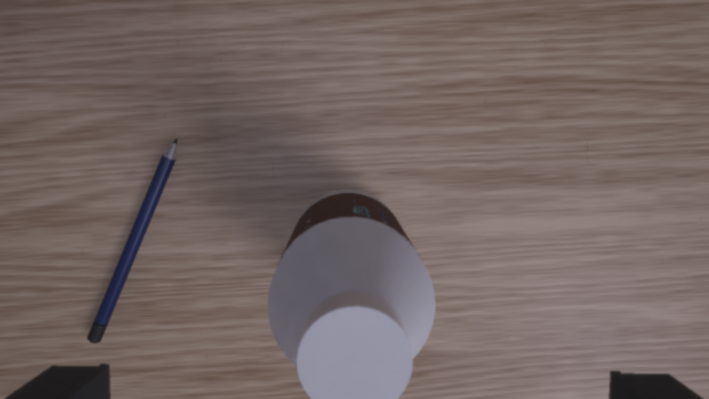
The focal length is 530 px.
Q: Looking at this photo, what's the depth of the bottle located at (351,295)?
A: Looks like 14.3 cm.
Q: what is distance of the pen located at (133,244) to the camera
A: The depth is 26.5 cm.
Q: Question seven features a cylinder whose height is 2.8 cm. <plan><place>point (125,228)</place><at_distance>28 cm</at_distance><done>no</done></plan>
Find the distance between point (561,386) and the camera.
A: Maybe 28.9 cm.
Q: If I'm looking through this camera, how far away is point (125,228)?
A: Its depth is about 27.1 cm.
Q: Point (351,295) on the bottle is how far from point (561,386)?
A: 20 cm or so.
